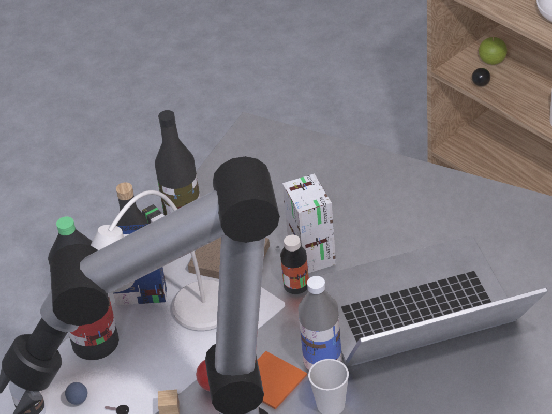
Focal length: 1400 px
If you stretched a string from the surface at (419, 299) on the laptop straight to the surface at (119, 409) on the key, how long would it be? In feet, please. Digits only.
1.9

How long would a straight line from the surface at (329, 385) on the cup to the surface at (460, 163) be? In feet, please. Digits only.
3.5

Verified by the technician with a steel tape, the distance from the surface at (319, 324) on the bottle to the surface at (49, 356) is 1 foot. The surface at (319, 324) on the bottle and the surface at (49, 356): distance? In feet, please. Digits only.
1

